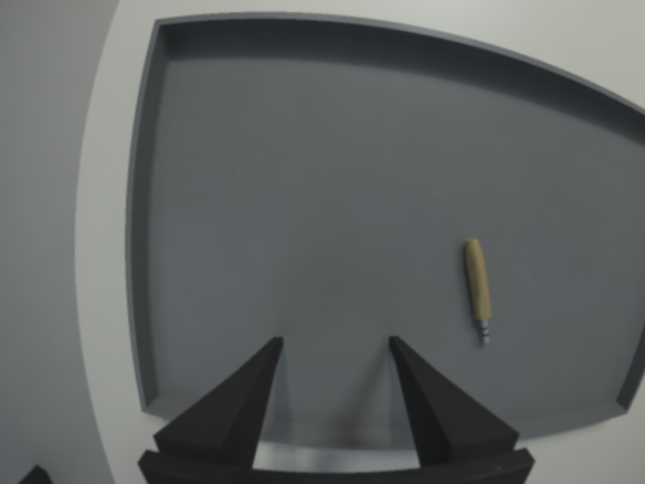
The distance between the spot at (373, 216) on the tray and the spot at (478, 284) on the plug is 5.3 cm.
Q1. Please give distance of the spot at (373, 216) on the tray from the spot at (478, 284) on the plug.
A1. 5.3 cm

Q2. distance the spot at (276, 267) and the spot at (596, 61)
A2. Roughly 20.4 cm

